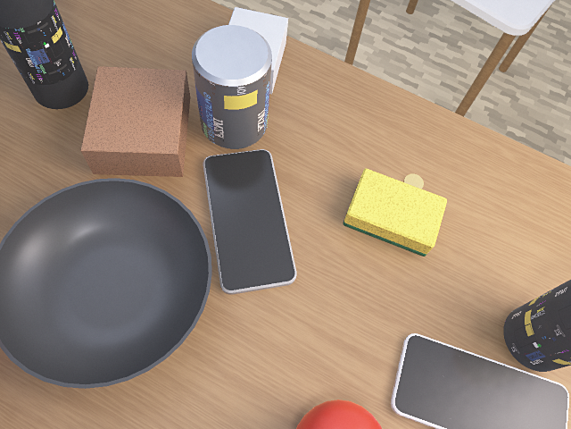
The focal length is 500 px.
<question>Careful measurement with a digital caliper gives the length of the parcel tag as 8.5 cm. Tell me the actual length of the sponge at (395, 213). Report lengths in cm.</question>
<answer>8.7</answer>
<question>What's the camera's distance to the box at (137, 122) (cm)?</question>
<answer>49.2</answer>
